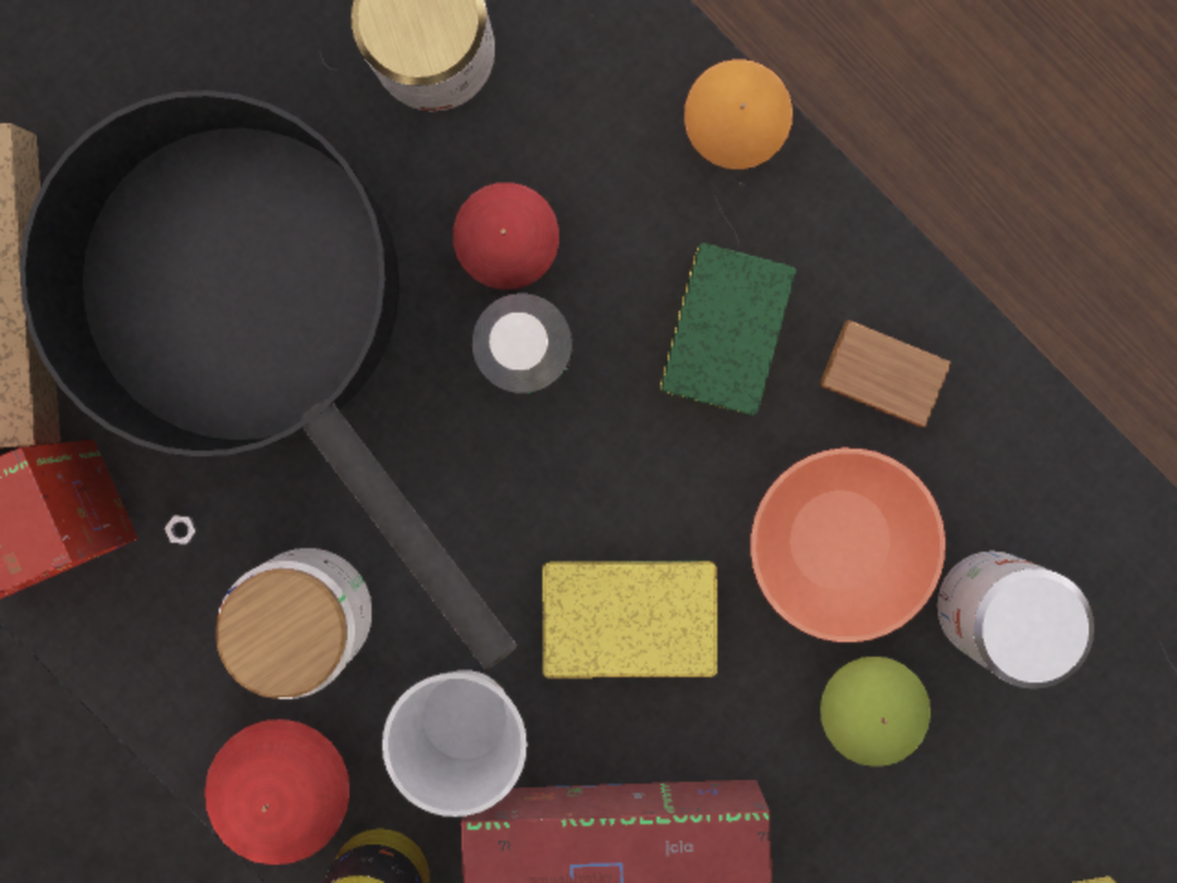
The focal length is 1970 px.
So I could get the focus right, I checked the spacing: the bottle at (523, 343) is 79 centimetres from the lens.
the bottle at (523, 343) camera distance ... 79 centimetres
